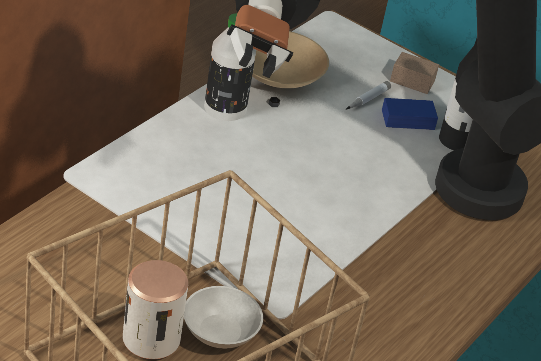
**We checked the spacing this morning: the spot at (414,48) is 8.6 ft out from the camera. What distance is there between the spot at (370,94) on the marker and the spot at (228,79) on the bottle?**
0.9 ft

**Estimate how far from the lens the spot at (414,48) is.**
8.6 ft

